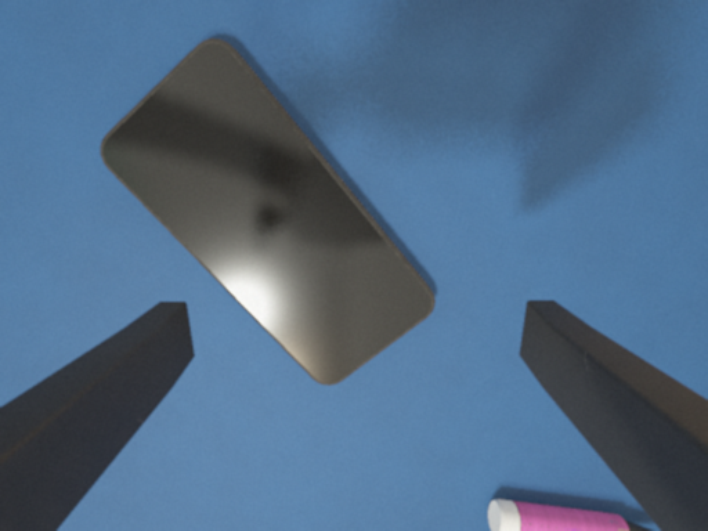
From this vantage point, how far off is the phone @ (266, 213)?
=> 17.3 centimetres
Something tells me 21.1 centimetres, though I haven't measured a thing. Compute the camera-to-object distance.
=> 17.3 centimetres
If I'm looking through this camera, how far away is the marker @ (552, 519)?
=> 21.7 centimetres
